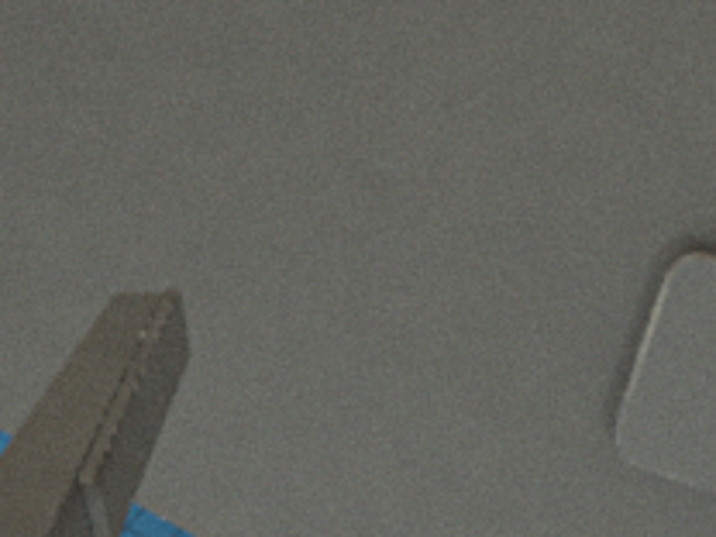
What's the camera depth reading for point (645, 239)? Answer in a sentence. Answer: The distance from the camera to point (645, 239) is 311 millimetres.
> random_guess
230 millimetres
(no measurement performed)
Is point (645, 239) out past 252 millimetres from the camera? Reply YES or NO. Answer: YES.
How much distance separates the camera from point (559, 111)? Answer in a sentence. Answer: The z-distance from the camera to point (559, 111) is 308 millimetres.
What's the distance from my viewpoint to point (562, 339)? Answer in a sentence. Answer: Relative to the camera, point (562, 339) sits at a depth of 329 millimetres.
